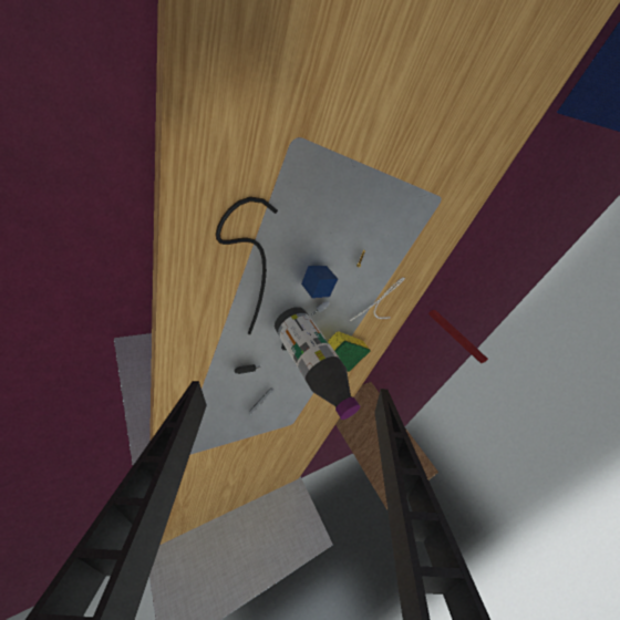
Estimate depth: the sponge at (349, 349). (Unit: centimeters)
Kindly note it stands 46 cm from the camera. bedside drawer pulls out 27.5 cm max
46 cm.
